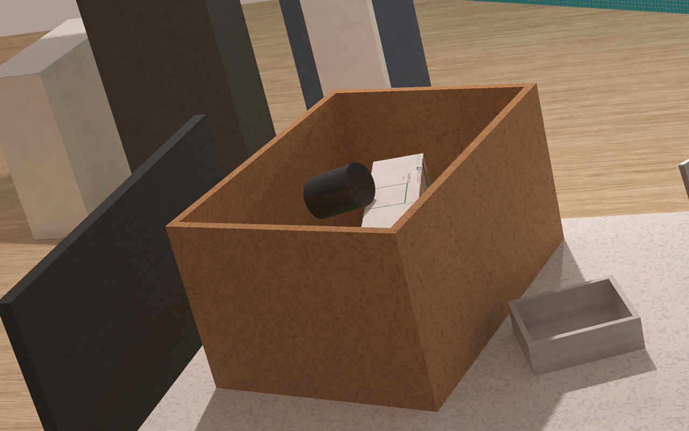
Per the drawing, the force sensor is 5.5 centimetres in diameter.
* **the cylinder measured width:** 5 centimetres
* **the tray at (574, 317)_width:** 14 centimetres
